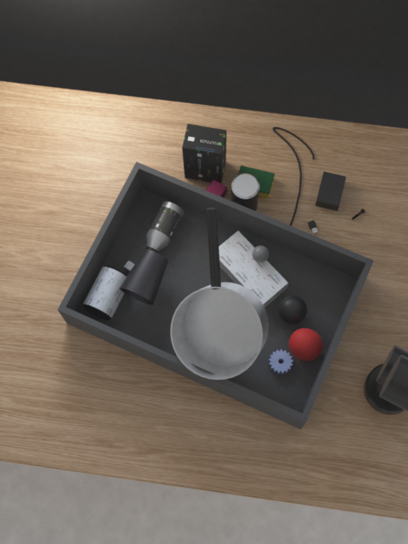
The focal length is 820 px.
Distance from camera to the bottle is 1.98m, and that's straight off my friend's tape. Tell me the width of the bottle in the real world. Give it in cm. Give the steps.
Distance from the camera = 198.0 cm (from the question)
Edge pixels: (153, 222), (173, 233)
Span in pixels = √((173 - 153)² + (233 - 222)²) = 23 px
Actual span = distance from the camera · span in pixels / focal length = 198.0 · 23 / 820 = 5.6 cm
